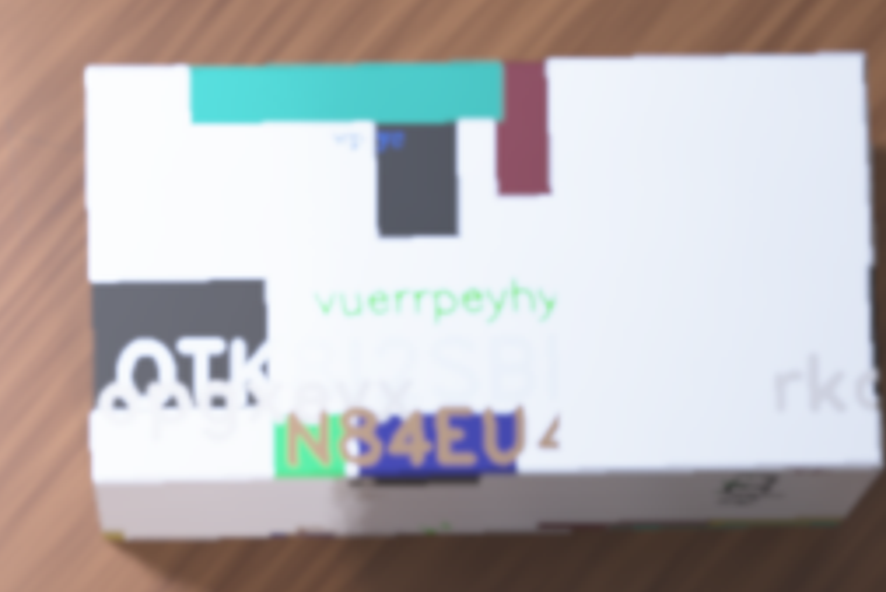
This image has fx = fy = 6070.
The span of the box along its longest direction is 12.2 centimeters.
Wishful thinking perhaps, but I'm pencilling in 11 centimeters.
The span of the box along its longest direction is 12.2 centimeters.
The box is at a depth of 94.7 centimeters.
